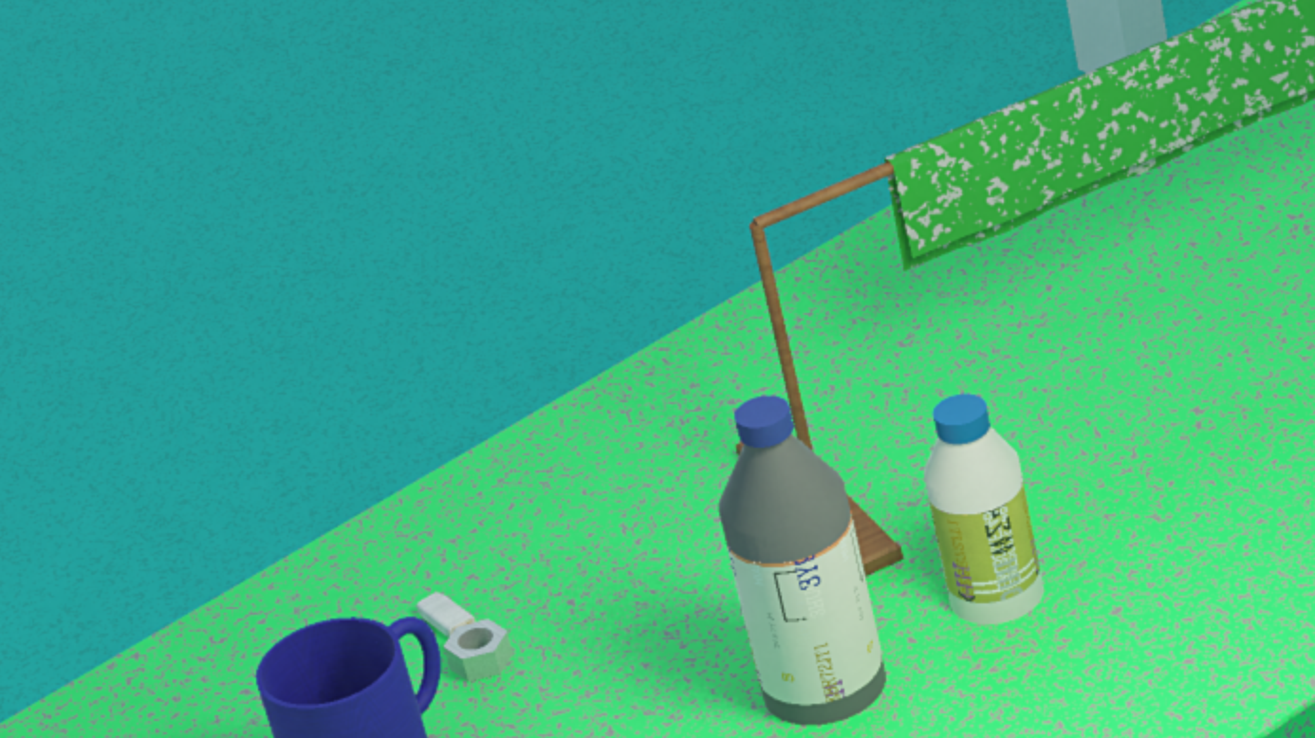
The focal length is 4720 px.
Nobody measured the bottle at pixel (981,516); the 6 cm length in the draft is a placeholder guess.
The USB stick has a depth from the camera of 272 cm.
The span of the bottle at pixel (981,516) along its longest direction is 14 cm.
